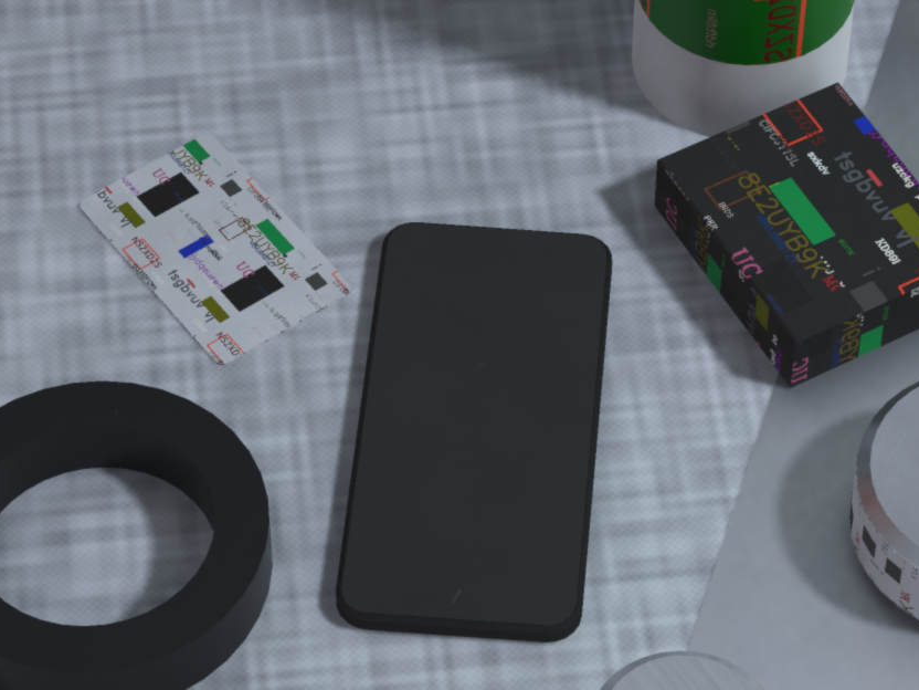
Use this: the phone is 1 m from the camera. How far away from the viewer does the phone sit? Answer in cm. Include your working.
Distance ~ 100.0 cm (your figure)
No estimate is needed, so the answer is 100.0 cm.
